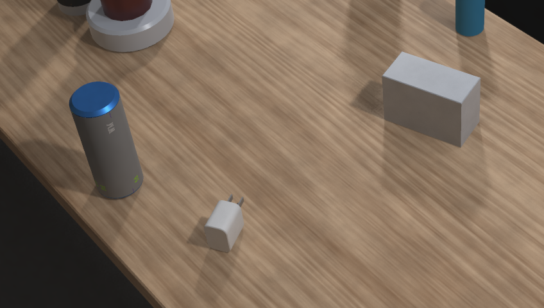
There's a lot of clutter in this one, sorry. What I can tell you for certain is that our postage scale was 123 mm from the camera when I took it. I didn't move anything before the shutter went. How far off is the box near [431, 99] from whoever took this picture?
1202 mm
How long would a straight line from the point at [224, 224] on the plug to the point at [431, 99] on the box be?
263 mm
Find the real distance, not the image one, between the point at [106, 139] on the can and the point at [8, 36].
361 mm
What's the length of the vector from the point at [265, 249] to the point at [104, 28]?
394 mm
